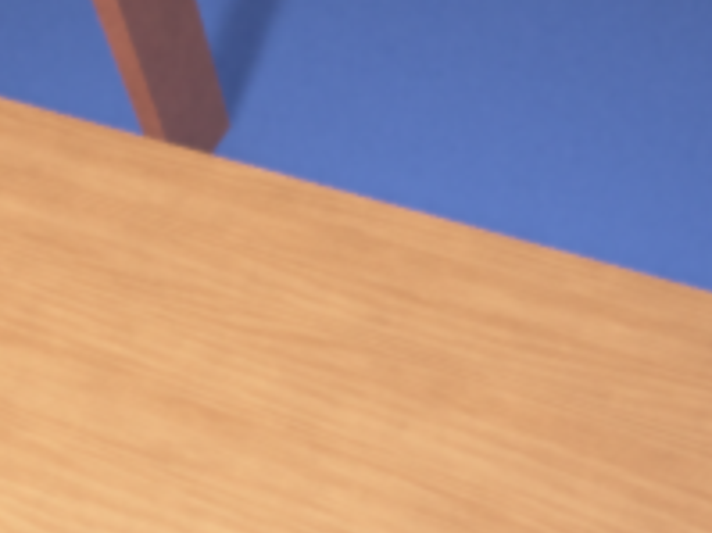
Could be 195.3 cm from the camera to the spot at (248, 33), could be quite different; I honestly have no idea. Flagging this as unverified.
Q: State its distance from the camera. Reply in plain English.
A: The distance from the camera to the spot at (248, 33) is 177.6 cm.
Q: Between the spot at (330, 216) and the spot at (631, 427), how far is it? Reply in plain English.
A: A string stretched from the spot at (631, 427) to the spot at (330, 216) would measure 25.2 cm.
